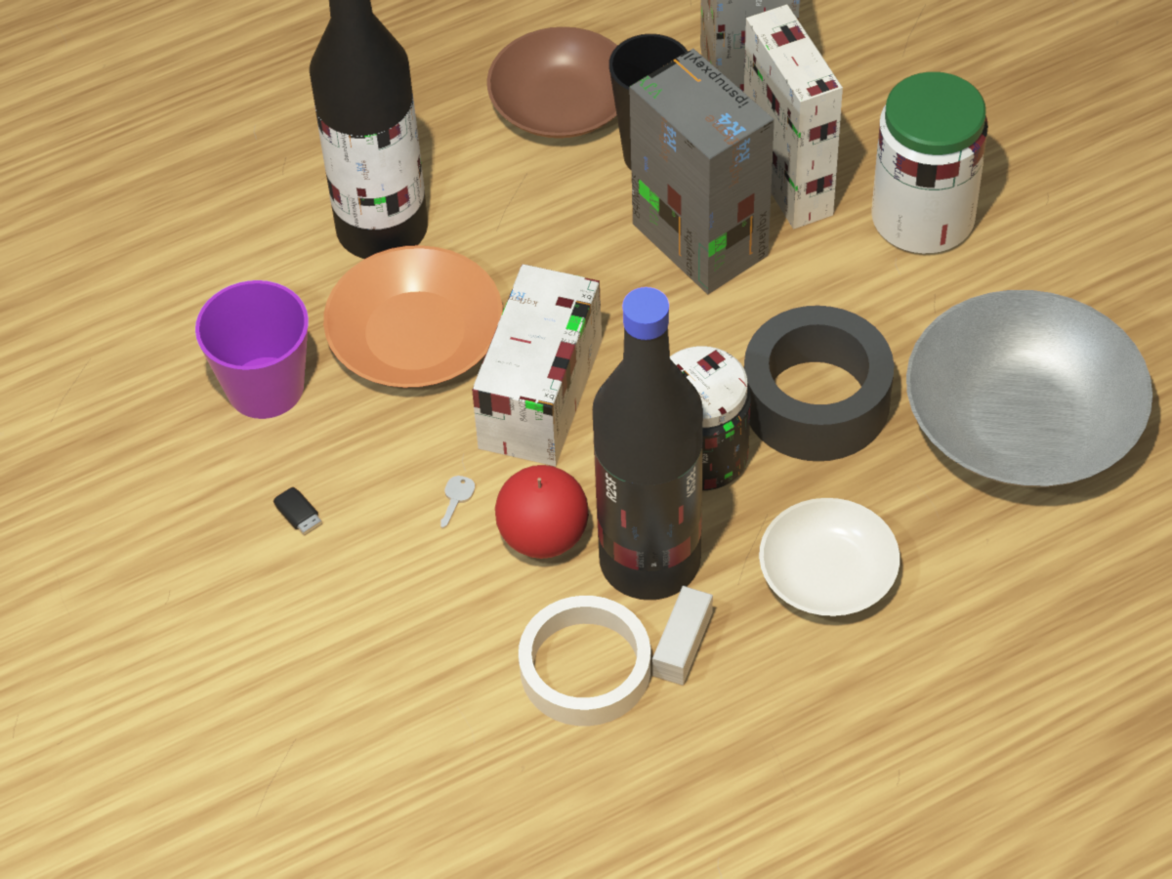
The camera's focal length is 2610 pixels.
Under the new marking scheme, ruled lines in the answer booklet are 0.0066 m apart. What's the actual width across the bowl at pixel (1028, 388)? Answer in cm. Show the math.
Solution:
Distance from the camera ≈ 197.1 cm
Edge pixels: (907, 388), (1151, 388)
Span in pixels = 1151 - 907 = 244 px
True span = distance from the camera · span in pixels / focal length = 197.1 · 244 / 2610 = 18.4 cm
